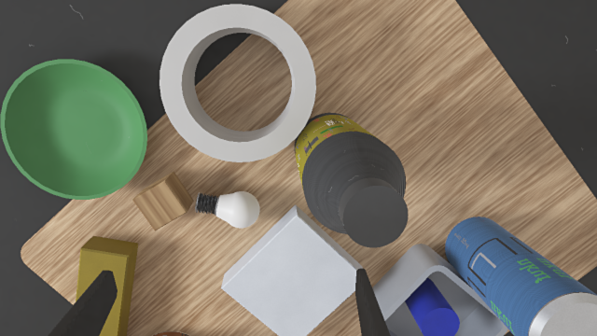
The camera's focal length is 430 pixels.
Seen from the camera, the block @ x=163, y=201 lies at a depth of 0.322 meters.
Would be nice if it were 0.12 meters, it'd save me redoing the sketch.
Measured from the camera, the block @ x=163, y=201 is 0.322 meters away.
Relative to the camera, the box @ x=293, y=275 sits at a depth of 0.347 meters.
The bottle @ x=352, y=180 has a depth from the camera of 0.208 meters.
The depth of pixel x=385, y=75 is 0.338 meters.
